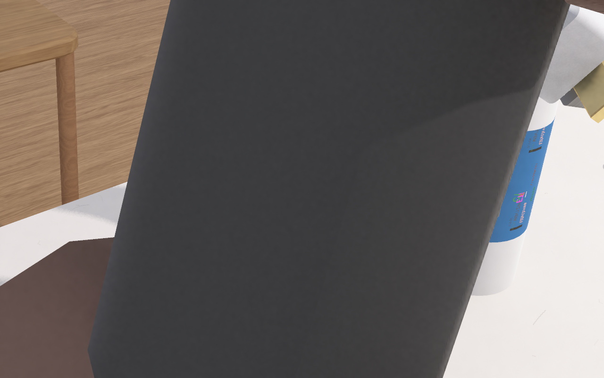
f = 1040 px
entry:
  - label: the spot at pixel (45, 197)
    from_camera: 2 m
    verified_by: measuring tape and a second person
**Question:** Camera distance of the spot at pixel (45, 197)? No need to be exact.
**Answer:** 2 m

